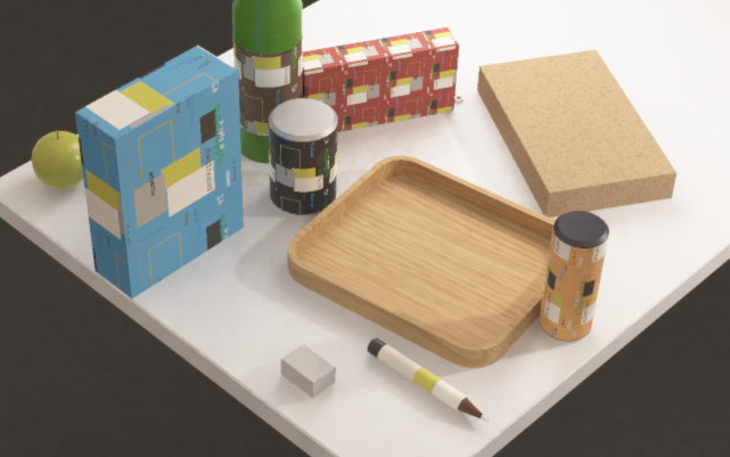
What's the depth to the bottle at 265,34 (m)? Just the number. 1.63
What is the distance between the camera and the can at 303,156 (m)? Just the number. 1.62
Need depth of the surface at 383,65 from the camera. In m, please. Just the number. 1.75
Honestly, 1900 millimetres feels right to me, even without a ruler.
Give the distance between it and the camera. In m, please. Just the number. 1.75
